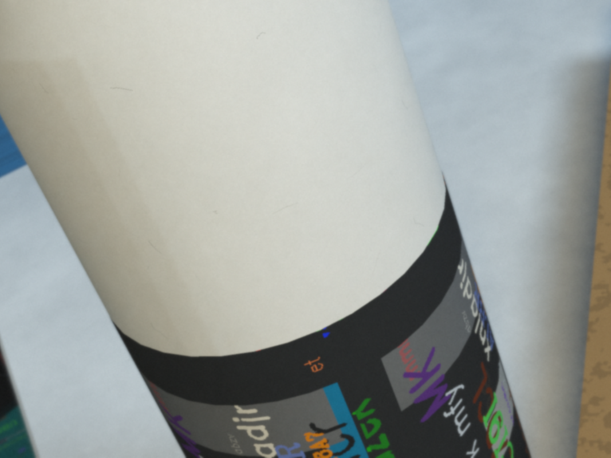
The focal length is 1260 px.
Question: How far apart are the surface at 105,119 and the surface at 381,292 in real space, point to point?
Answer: 7.3 centimetres

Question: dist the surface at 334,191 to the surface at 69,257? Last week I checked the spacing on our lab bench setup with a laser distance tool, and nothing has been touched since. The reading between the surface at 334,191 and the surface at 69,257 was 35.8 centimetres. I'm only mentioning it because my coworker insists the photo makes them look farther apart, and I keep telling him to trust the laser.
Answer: 35.8 centimetres

